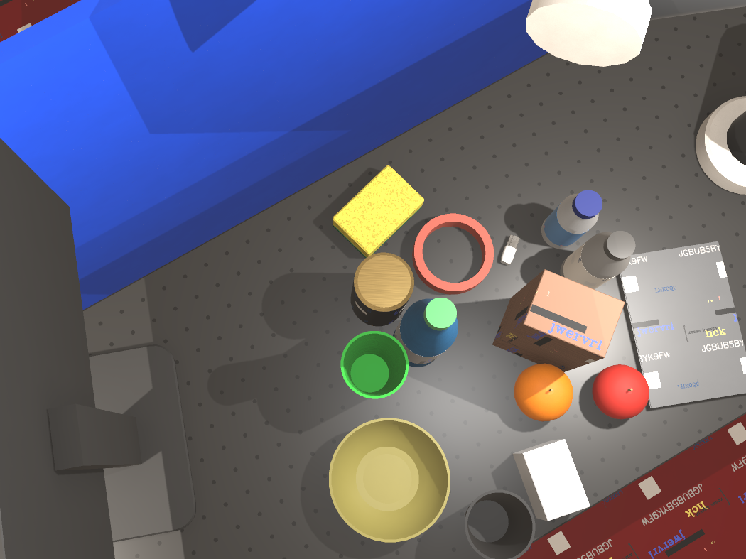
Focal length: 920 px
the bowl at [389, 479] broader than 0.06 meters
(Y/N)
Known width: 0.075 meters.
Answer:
Y
